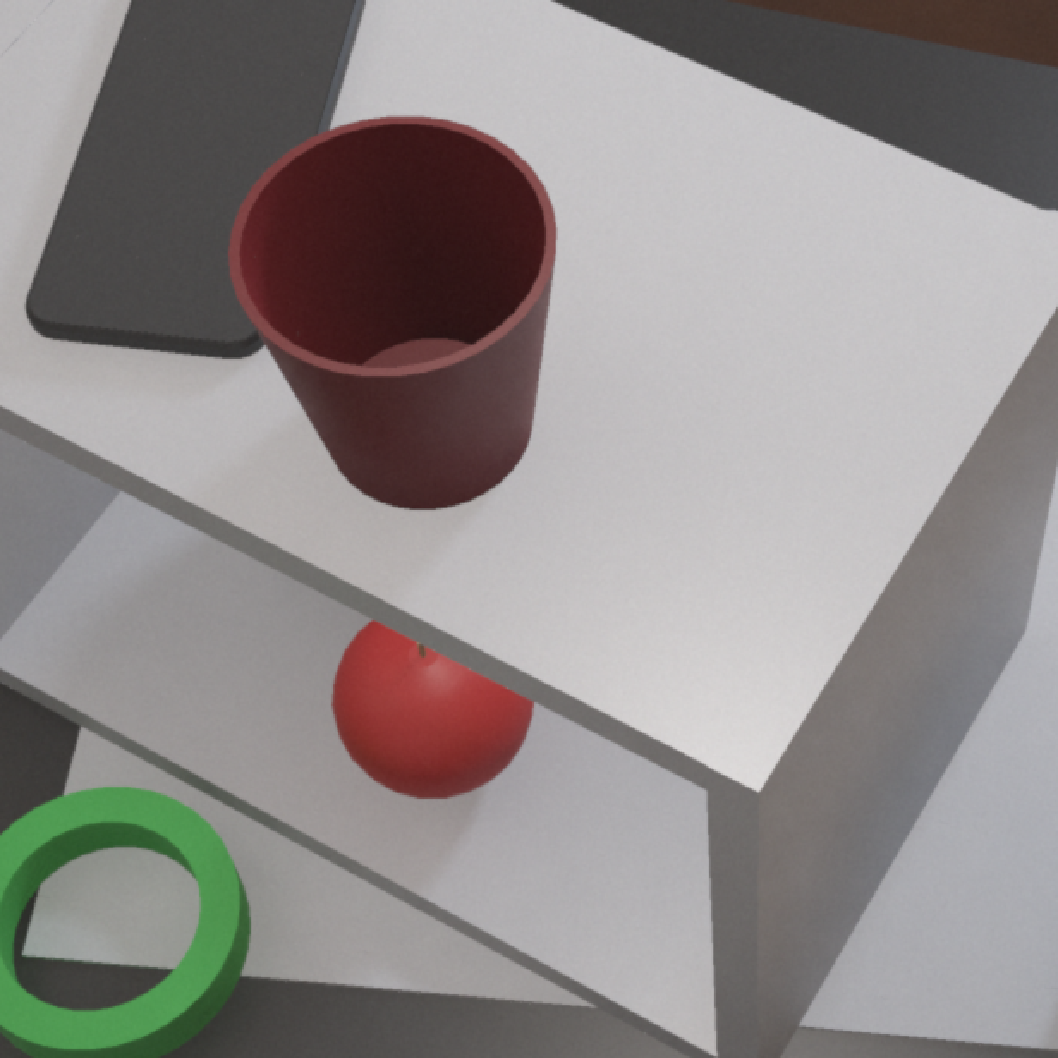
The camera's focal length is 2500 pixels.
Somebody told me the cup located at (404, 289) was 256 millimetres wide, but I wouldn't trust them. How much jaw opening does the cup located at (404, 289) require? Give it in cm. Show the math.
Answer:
Distance from the camera ≈ 68.5 cm
Endpoints: (288, 380), (556, 223)
Apparent size = √((556 - 288)² + (380 - 223)²) = 311 px
Real size = distance from the camera × apparent size / focal length = 68.5 × 311 / 2500 = 8.5 cm
